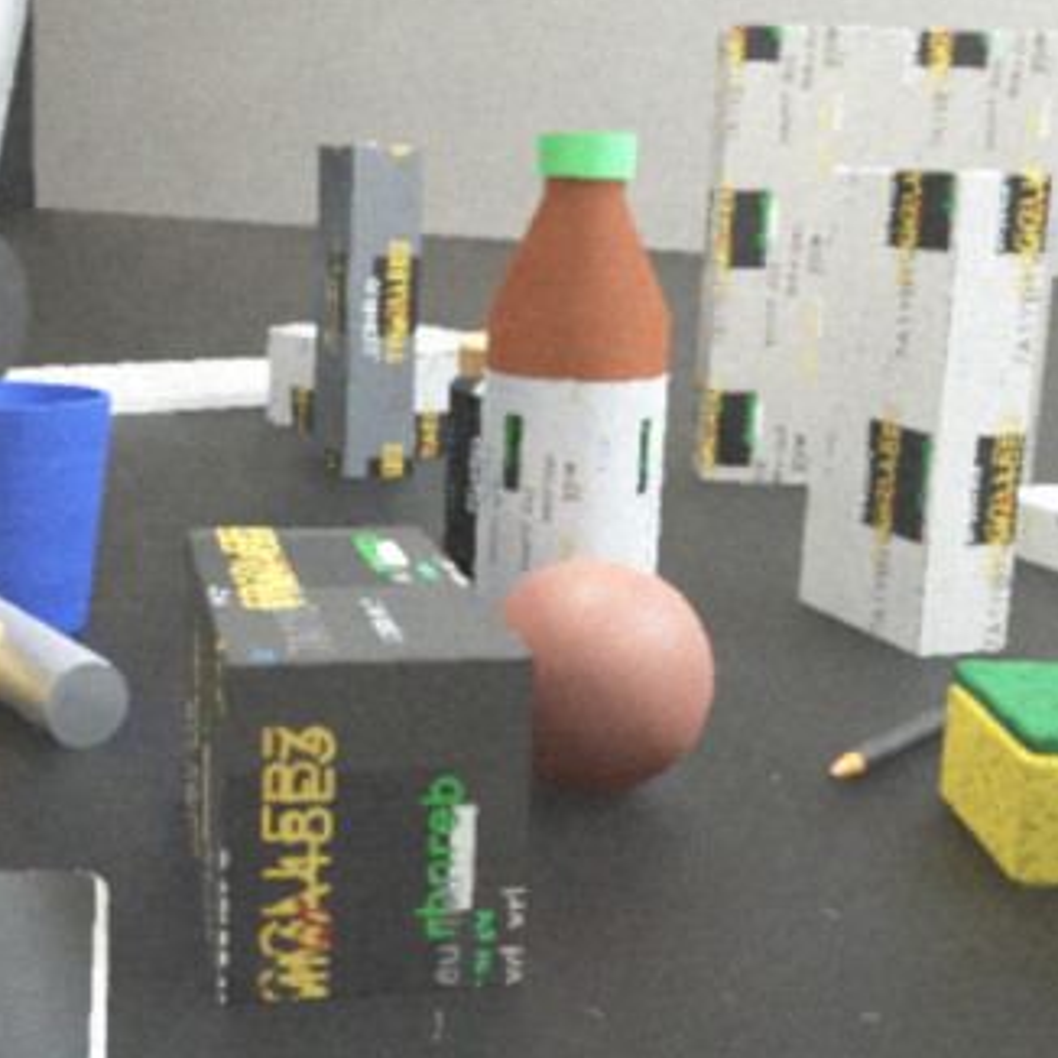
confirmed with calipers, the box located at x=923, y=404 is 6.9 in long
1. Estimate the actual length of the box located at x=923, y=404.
6.9 in
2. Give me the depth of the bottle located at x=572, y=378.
20.6 in
